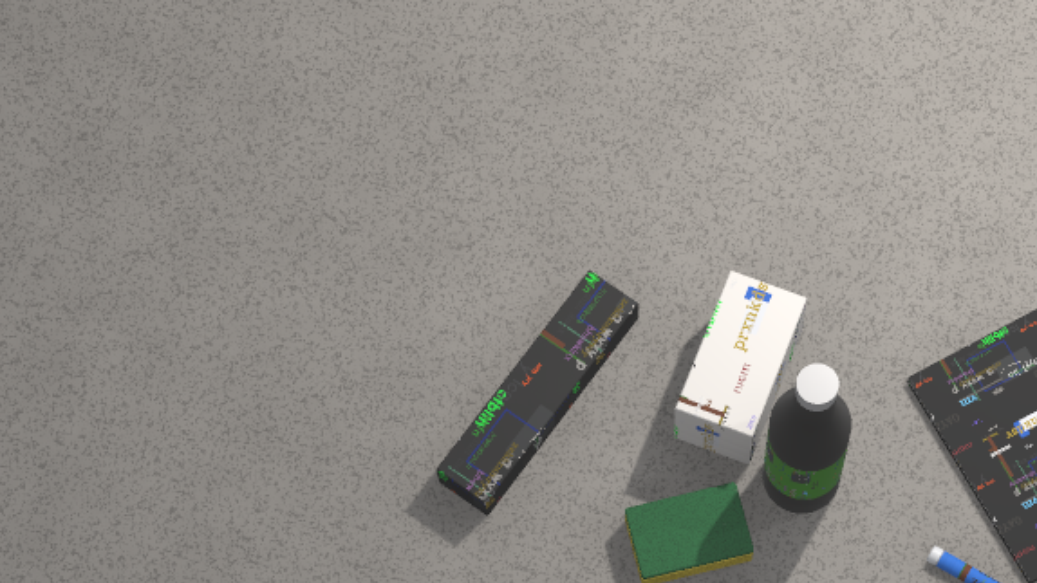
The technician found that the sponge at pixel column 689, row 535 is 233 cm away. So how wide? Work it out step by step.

Depth = 233.0 cm, as given
Edge pixels: (679, 495), (698, 572)
Apparent size = √((698 − 679)² + (572 − 495)²) = 79 px
Focal length ≈ 3140 px
Physical size = depth × apparent size ÷ focal length = 233.0 × 79 ÷ 3140 = 5.9 cm
